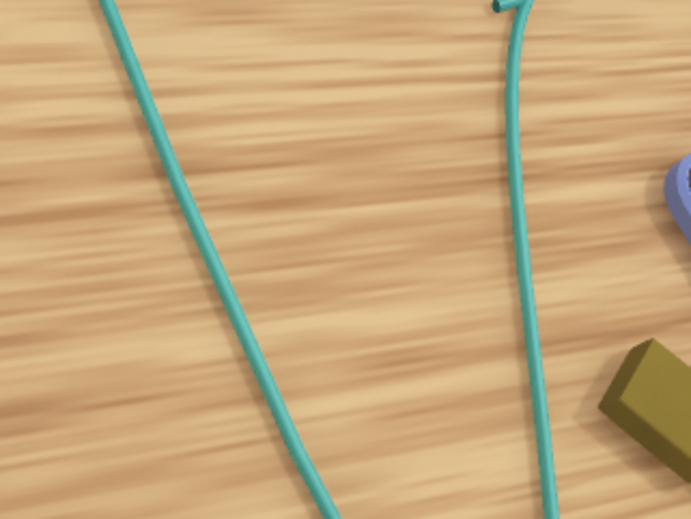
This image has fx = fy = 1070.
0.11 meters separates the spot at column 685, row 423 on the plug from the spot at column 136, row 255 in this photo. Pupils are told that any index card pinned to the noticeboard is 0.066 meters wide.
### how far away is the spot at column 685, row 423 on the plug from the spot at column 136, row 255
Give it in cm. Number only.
11

